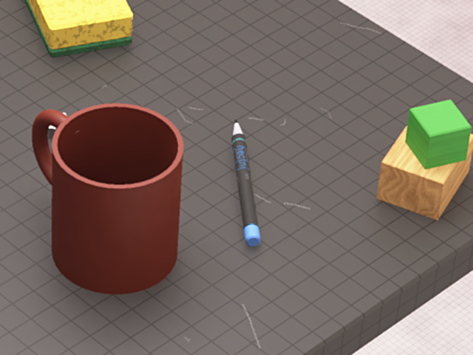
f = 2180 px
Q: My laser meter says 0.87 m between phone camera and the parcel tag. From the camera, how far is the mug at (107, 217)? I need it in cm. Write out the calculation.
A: True size ≈ 7.5 cm
Edges: (52, 205), (179, 192)
Size in pixels = √((179 − 52)² + (205 − 192)²) = 128 px
Depth = focal length × true size / size in pixels = 2180 × 7.5 / 128 = 127.7 cm
